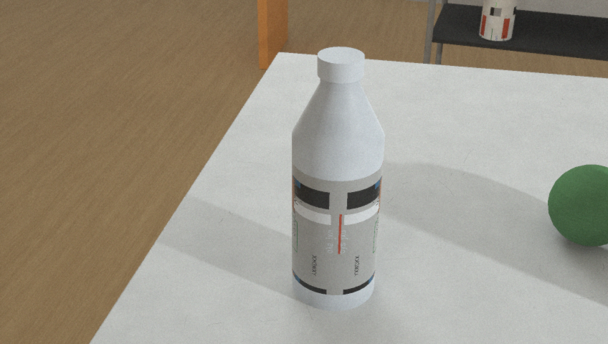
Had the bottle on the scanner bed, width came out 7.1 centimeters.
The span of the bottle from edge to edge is 7.1 centimeters.
